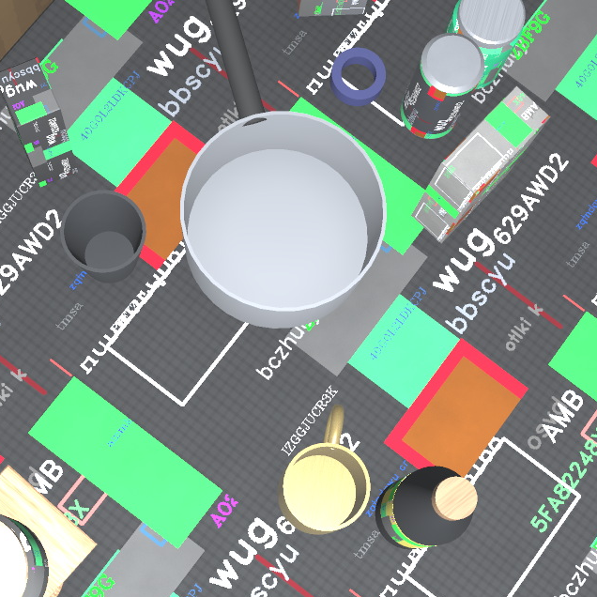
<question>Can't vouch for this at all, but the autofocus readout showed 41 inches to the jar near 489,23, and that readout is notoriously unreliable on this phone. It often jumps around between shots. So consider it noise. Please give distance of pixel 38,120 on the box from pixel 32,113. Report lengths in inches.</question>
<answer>Straight line: 0.3 inches.</answer>
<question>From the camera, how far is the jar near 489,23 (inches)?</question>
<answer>48.2 inches or so.</answer>
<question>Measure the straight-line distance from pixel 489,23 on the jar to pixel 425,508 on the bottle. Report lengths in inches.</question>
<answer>Somewhere around 16.5 inches.</answer>
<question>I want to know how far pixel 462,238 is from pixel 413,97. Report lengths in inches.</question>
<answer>Somewhere around 5.5 inches.</answer>
